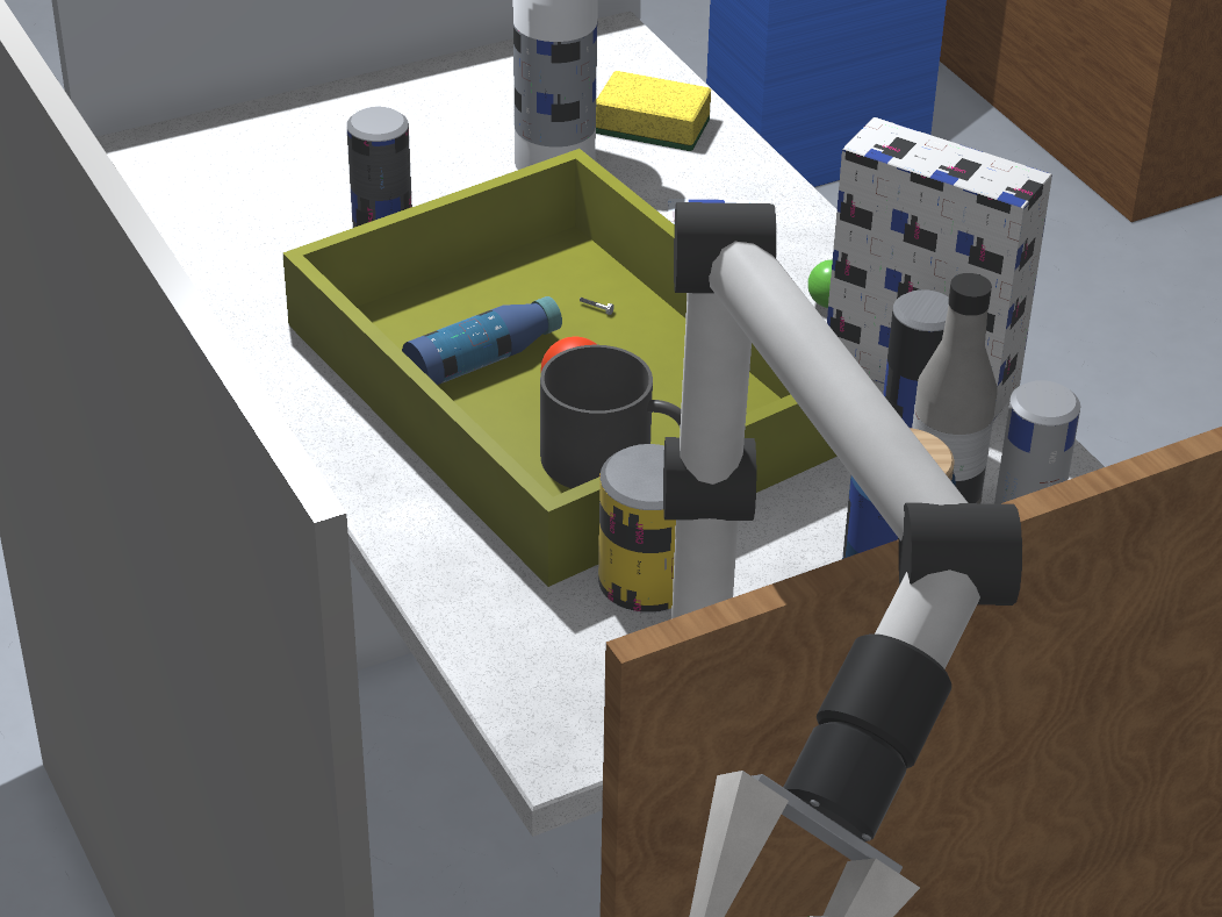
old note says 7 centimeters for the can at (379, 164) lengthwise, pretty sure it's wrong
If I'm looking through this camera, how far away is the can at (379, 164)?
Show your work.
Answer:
Actual span ≈ 9.5 cm
Opposite edges: (376, 107), (383, 217)
Span in pixels = √((383 - 376)² + (217 - 107)²) = 110 px
Focal length ≈ 2450 px
Distance from the camera = focal length × actual span / span in pixels = 2450 × 9.5 / 110 = 211.6 cm
